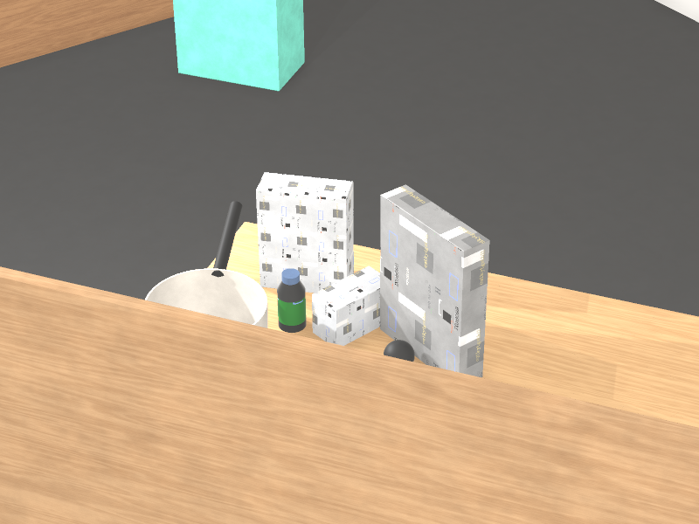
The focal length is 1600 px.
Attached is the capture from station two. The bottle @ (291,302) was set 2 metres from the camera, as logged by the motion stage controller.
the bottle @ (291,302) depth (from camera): 2 metres
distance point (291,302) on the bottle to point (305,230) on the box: 0.1 metres
